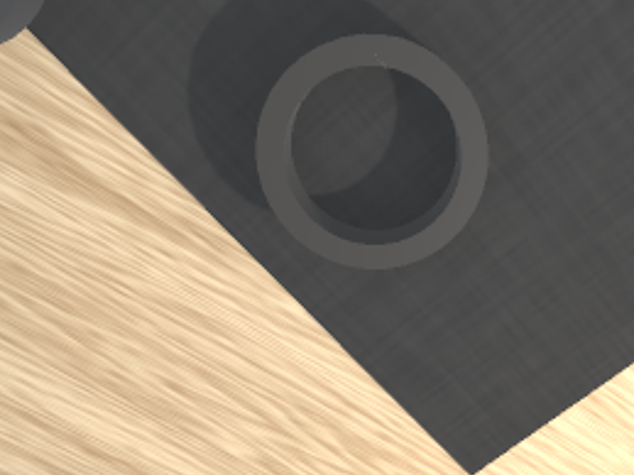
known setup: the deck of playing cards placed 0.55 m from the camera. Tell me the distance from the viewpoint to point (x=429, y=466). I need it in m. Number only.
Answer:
0.38
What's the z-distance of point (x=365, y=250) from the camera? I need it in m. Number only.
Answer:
0.31
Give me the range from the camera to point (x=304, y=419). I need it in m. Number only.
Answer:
0.37
